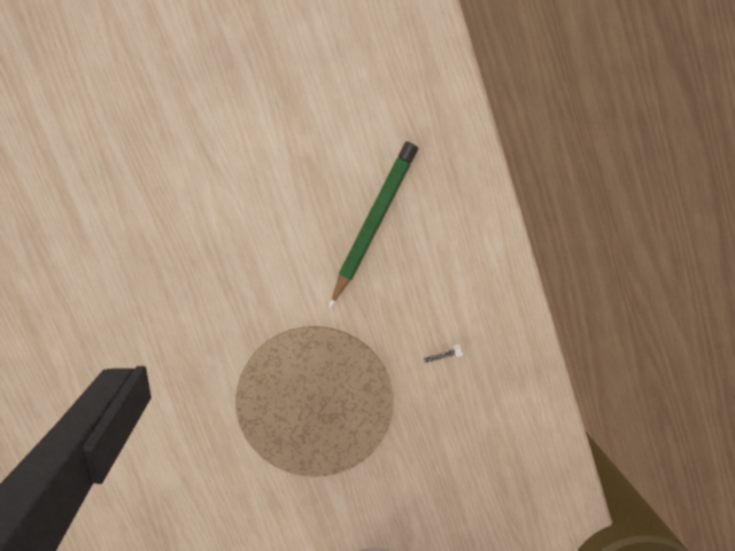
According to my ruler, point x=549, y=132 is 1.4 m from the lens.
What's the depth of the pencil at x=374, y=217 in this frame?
0.439 m
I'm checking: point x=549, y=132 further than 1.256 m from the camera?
yes
